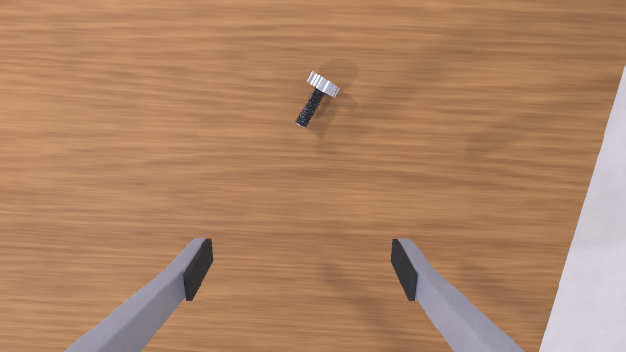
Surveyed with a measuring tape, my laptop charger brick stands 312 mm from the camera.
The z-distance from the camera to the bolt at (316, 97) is 181 mm.
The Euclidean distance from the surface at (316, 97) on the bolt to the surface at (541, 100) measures 132 mm.
